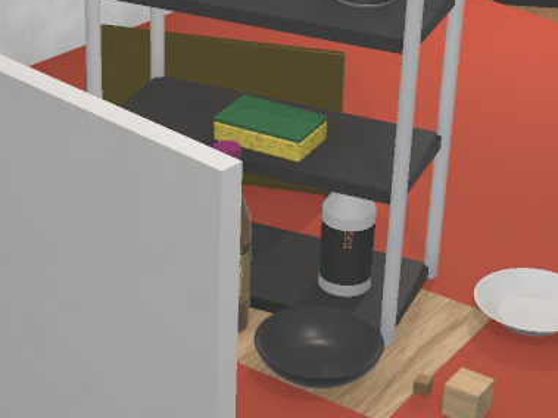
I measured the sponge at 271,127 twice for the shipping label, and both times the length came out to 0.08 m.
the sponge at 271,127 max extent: 0.08 m
